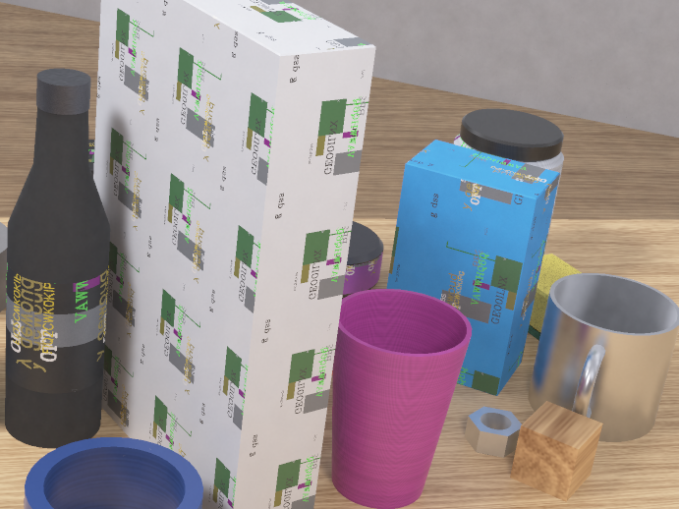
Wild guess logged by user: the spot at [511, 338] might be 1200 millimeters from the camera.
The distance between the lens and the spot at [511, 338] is 964 millimeters.
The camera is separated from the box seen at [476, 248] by 942 millimeters.
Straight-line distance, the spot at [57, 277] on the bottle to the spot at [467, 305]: 298 millimeters.
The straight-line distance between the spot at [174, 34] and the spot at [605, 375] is 374 millimeters.
